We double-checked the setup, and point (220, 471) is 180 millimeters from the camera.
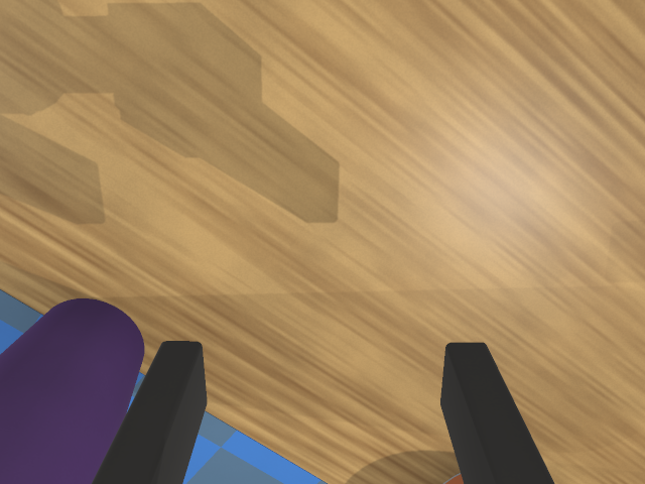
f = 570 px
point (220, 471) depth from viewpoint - 180 millimeters.
